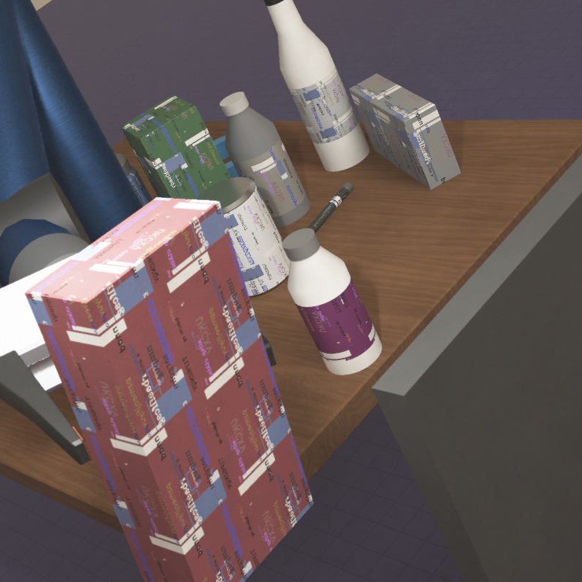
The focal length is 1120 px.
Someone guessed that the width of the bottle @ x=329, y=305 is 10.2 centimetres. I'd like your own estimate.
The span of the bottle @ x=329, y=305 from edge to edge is 5.3 centimetres.
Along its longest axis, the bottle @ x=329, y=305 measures 13.8 centimetres.
